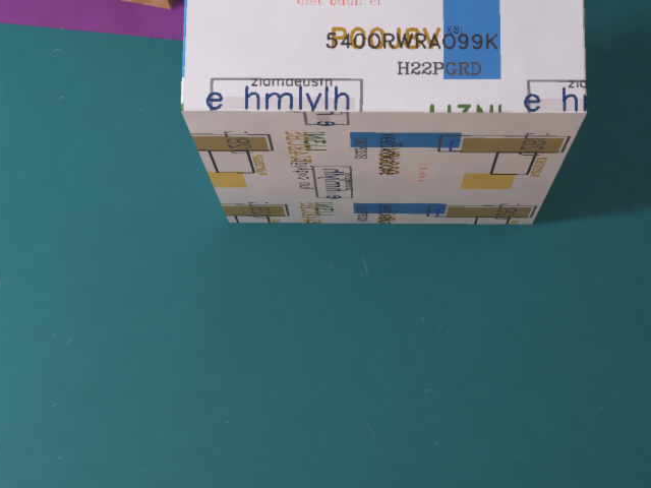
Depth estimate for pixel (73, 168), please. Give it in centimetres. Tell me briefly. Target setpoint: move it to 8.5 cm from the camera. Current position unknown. In camera coordinates, pixel (73, 168) has a depth of 84.8 cm.
